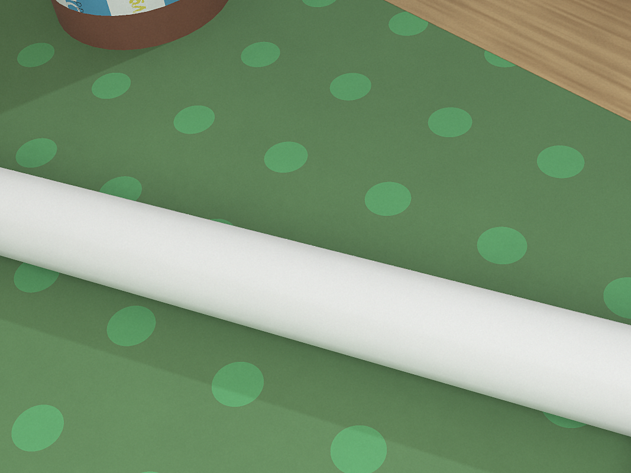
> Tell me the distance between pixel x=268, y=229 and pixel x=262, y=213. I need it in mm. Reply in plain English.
7 mm or so.
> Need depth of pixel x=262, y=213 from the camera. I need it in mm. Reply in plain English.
Around 298 mm.
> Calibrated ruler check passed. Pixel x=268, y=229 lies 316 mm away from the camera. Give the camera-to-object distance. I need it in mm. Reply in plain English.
It's 316 mm away.
